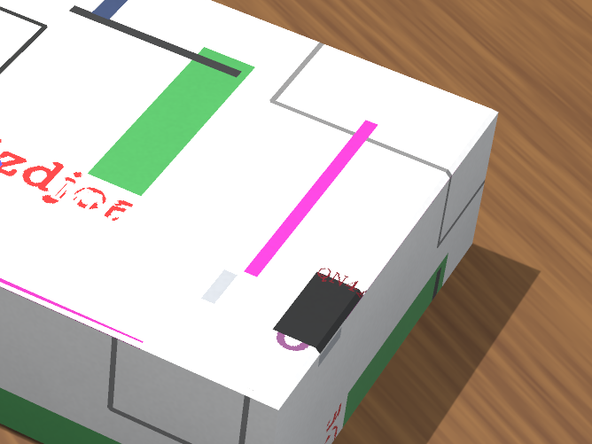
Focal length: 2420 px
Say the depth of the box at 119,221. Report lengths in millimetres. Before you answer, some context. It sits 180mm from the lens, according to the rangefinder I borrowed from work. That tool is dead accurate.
180
